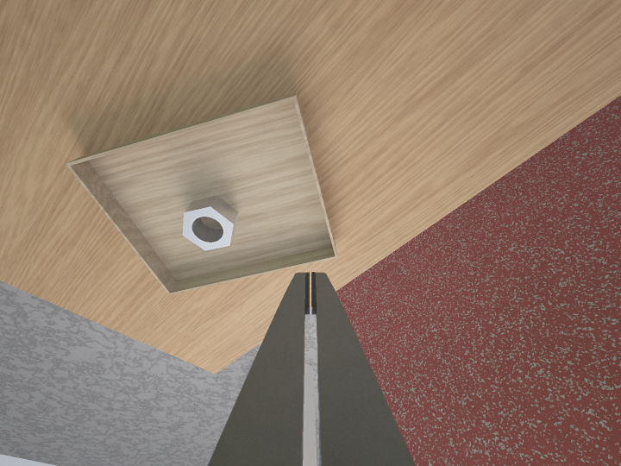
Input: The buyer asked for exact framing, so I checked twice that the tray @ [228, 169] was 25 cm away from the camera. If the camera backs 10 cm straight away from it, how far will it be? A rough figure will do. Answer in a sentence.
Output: That comes to 35 cm.
